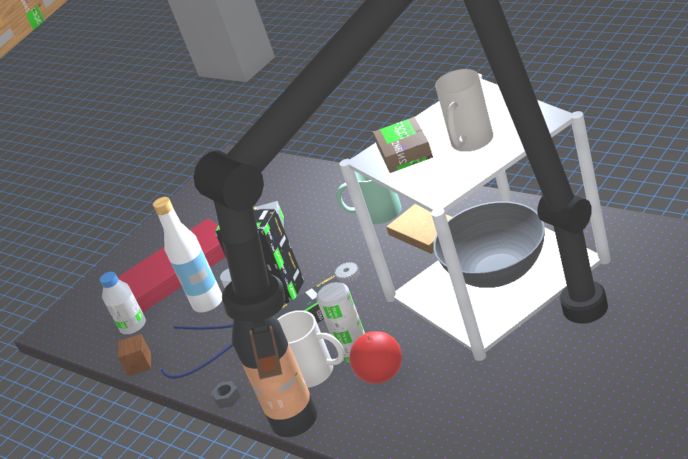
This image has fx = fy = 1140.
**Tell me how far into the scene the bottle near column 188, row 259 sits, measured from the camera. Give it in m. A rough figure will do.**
2

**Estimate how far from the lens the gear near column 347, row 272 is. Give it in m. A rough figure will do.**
2

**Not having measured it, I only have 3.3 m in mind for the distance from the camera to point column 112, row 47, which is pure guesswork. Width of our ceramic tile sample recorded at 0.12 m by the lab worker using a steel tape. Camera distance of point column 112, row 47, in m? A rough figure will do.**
5.2

